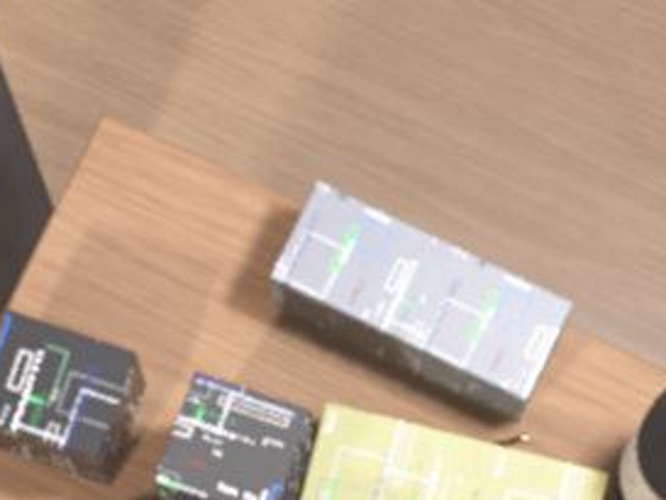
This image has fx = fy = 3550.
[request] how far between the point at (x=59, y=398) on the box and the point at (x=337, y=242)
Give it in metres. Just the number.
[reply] 0.19
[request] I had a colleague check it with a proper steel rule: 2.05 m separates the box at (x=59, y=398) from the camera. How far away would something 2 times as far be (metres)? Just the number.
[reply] 4.1
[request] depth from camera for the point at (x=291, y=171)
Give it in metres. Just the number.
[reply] 3.07
